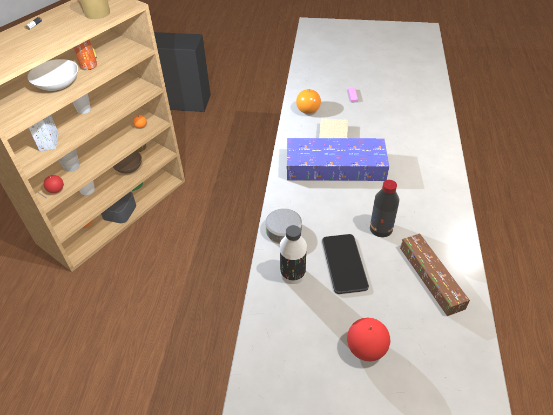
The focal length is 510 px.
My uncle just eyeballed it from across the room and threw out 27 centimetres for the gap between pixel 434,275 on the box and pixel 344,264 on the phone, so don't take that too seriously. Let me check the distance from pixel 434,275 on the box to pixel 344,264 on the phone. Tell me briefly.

Just about 19 centimetres.

